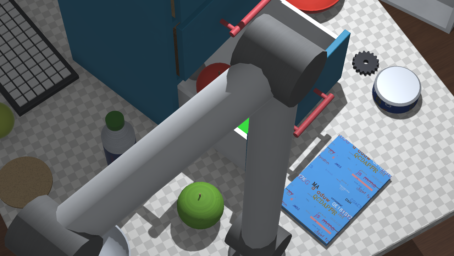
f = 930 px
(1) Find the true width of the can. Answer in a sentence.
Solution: Edge to edge, the can spans 0.08 m.
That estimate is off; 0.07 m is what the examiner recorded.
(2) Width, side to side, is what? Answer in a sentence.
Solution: The physical width of the can comes out to 0.07 m.
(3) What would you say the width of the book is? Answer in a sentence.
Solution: Measured across, the book comes to 0.1 m.
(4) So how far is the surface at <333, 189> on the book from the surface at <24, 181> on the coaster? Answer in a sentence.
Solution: A string stretched from the surface at <333, 189> on the book to the surface at <24, 181> on the coaster would measure 0.45 m.
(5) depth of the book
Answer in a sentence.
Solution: The range from the camera to the book is 1.35 m.
